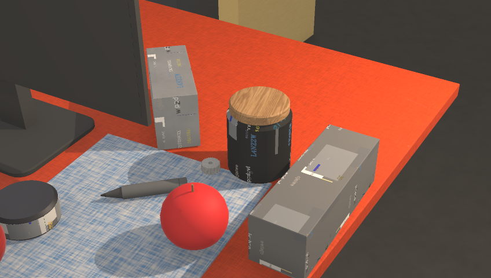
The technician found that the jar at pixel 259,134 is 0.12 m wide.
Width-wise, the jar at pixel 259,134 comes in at 0.12 m.
